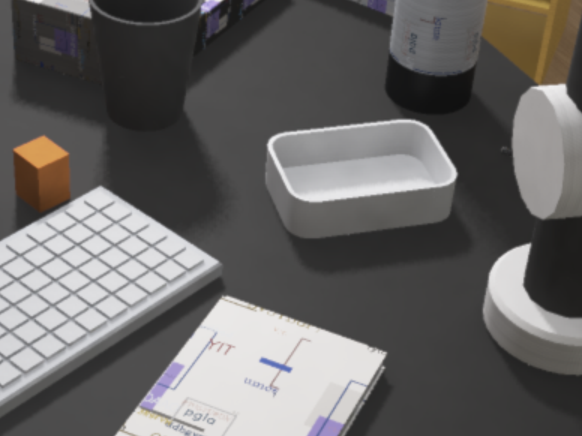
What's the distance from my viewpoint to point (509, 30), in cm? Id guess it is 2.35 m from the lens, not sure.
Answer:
289 cm
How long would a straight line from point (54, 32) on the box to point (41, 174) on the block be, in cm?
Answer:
19.7 cm
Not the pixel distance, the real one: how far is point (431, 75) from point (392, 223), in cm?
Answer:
17 cm
